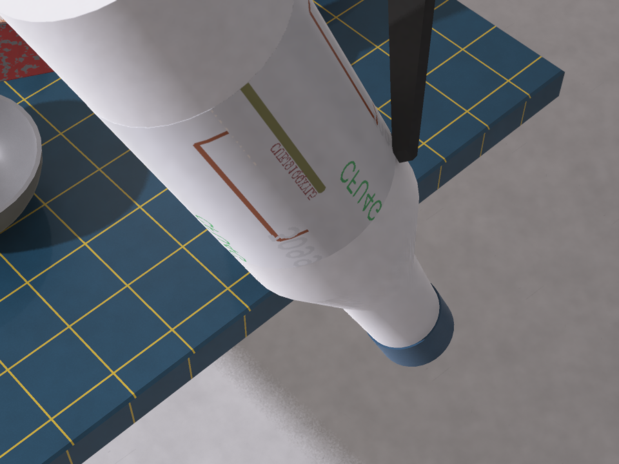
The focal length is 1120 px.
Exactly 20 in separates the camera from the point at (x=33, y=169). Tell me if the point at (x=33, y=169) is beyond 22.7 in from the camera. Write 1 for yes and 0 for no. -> 0
